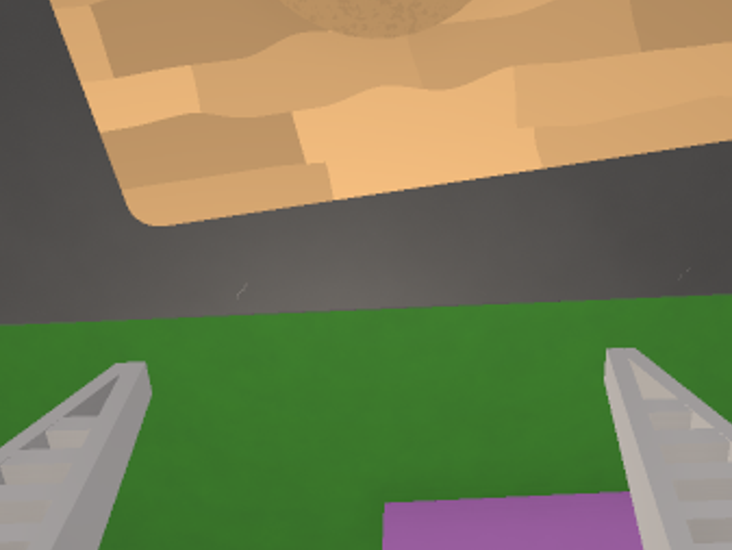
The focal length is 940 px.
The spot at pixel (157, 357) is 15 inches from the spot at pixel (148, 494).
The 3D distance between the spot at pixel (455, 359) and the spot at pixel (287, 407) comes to 14 inches.
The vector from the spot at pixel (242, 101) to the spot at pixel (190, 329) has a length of 58 inches.
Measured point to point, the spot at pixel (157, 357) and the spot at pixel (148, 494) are 15 inches apart.
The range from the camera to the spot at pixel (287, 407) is 79 inches.
